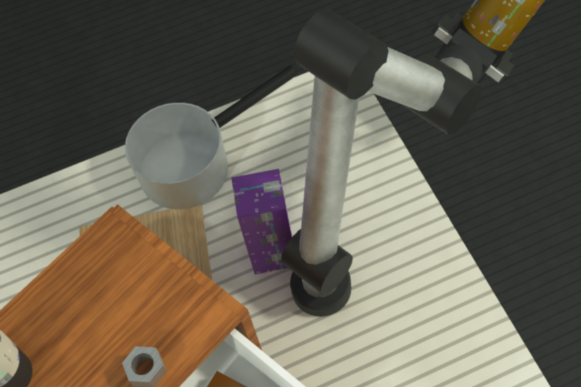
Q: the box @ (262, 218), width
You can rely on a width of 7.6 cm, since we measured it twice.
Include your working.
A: Actual span = 7.6 cm (as stated)
So the width is 7.6 cm.
